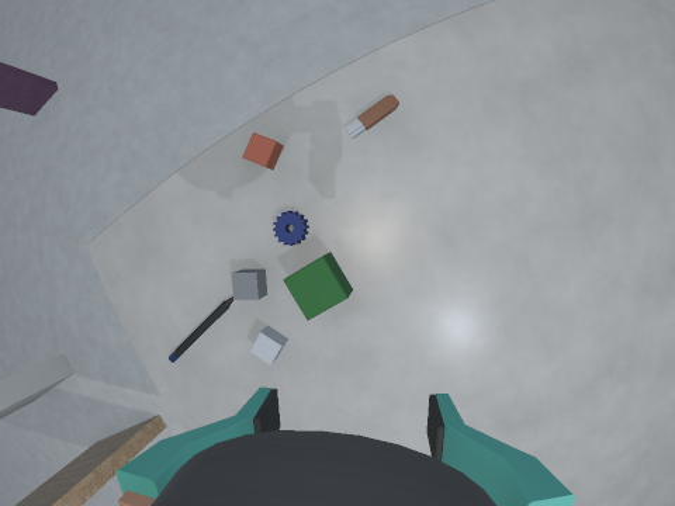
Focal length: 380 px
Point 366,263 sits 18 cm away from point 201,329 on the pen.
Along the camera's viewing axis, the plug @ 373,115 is 32.3 cm out.
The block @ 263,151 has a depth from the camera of 32.8 cm.
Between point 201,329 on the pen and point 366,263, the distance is 18 cm.
